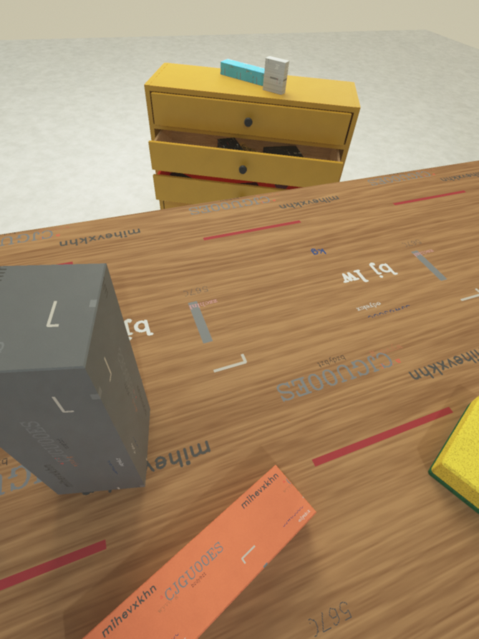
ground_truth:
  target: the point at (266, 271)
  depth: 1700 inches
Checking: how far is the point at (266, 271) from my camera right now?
It looks closer to 19.6 inches, so I'd double-check that 1700 inches.
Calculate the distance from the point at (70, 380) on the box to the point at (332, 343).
12.4 inches
